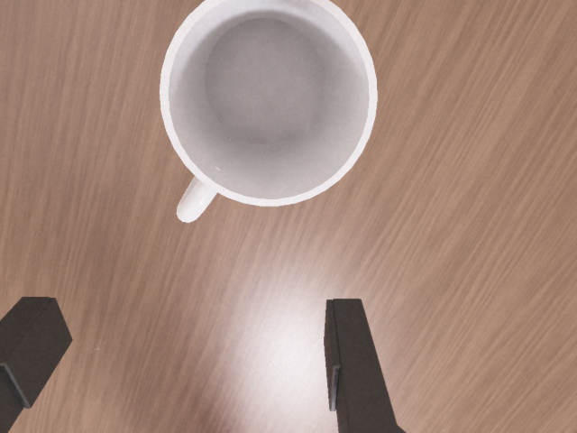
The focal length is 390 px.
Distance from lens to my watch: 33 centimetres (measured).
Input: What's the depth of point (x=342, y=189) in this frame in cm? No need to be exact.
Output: 28 centimetres
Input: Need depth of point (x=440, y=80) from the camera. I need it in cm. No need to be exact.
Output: 25 centimetres
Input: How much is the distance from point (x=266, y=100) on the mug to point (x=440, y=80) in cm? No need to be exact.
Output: 11 centimetres
